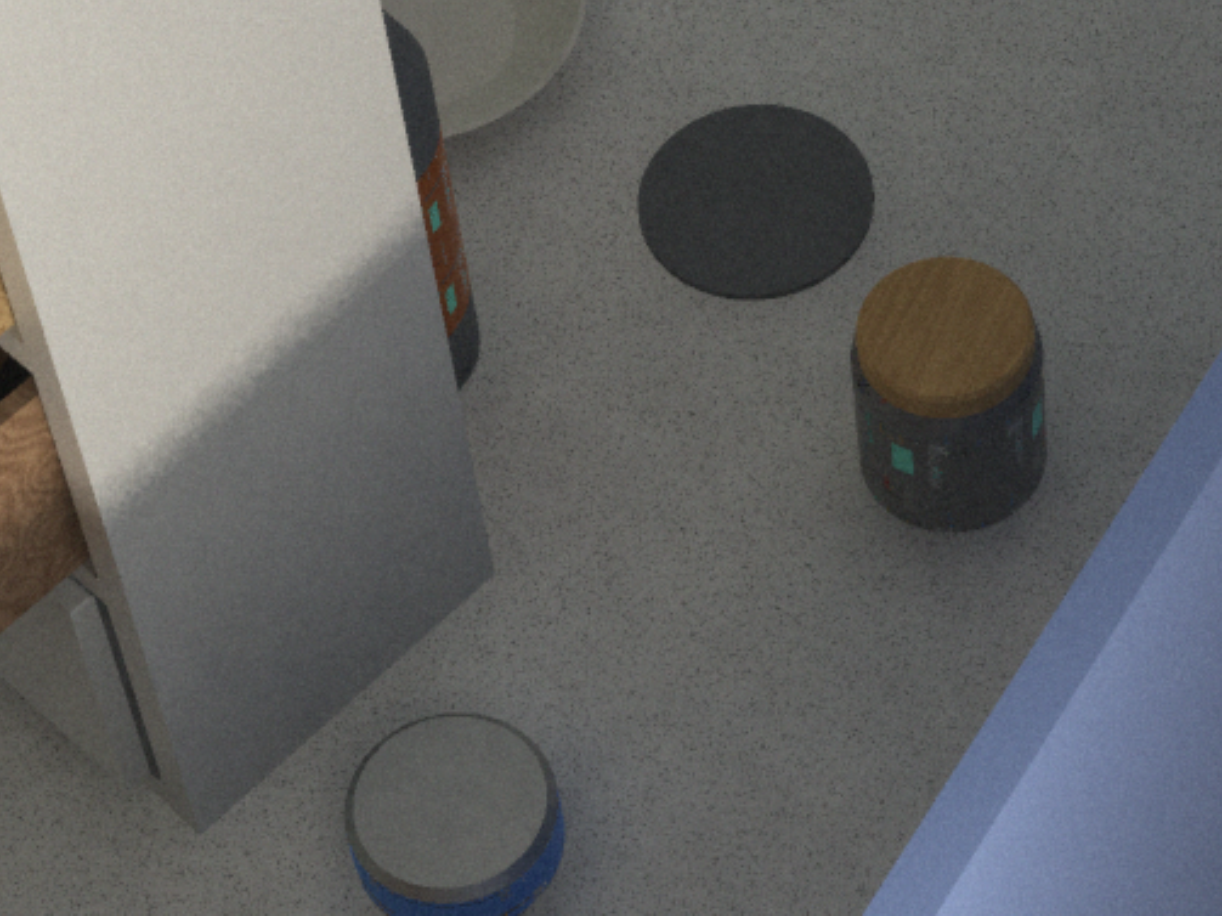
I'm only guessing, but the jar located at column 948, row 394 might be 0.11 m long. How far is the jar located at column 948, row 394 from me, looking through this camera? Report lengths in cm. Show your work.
True size ≈ 11.5 cm
Edge pixels: (943, 258), (953, 530)
Size in the image = √((953 − 943)² + (530 − 258)²) = 272 px
Focal length ≈ 4980 px
Distance from the camera = focal length × true size ÷ size in the image = 4980 × 11.5 ÷ 272 = 210.6 cm
